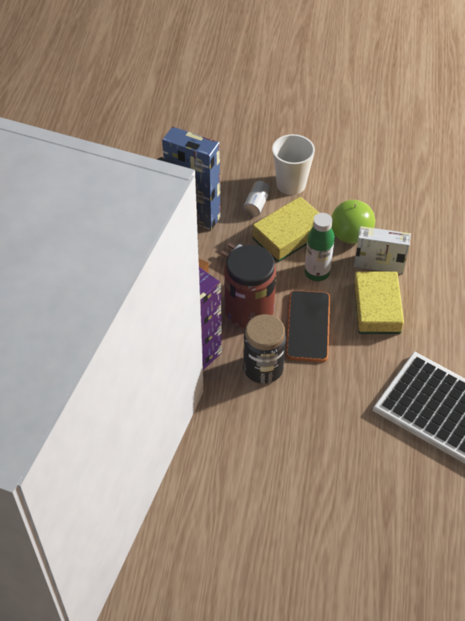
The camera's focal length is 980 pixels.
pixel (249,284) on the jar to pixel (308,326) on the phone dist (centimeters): 15
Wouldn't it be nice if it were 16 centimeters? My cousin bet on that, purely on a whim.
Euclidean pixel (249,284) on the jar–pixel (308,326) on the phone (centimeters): 15
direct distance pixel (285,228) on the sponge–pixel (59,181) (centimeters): 62
